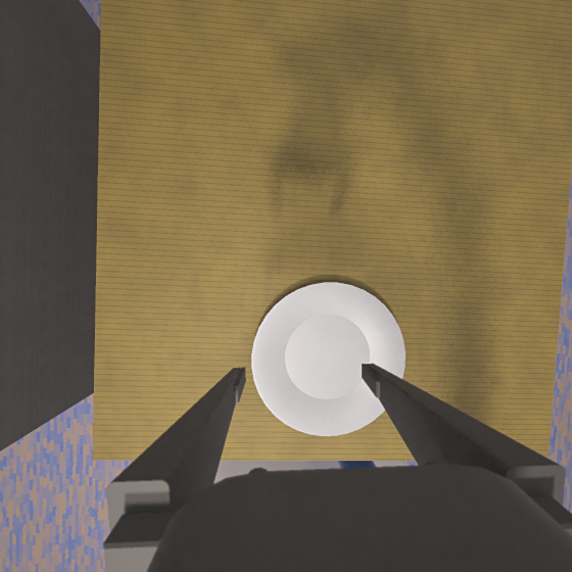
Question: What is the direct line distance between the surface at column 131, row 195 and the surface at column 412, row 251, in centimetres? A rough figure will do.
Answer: 43 cm.

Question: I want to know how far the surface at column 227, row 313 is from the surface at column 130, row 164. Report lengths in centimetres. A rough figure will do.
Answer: 26 cm.

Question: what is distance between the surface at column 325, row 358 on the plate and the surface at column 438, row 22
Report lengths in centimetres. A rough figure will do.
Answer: 54 cm.

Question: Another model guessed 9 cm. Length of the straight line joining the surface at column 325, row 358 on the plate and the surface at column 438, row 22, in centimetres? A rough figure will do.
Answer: 54 cm.

